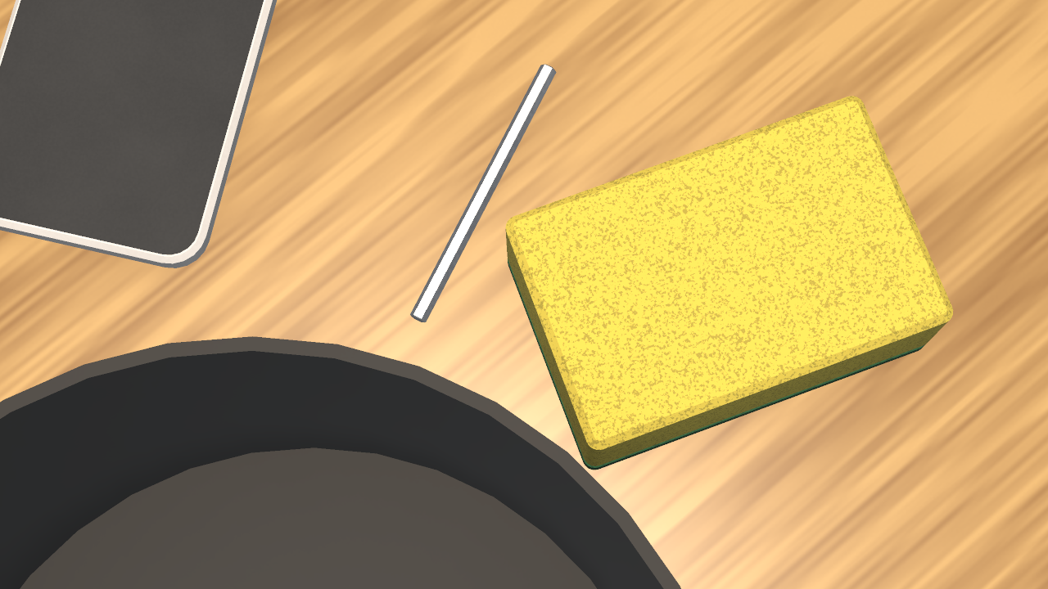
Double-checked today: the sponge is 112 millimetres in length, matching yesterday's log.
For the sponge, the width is 77 millimetres.
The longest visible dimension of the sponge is 112 millimetres.
